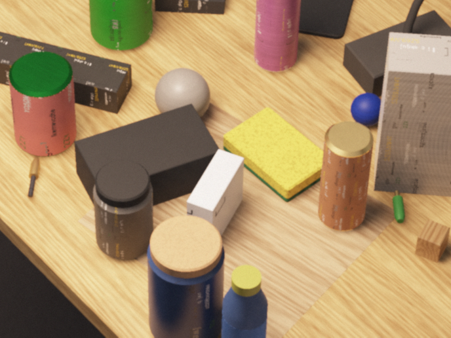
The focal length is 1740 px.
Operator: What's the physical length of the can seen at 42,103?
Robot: 0.13 metres.
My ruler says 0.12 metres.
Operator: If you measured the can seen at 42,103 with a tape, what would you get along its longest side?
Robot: 0.12 metres.
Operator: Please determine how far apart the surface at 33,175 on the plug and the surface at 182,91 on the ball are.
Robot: 0.19 metres.
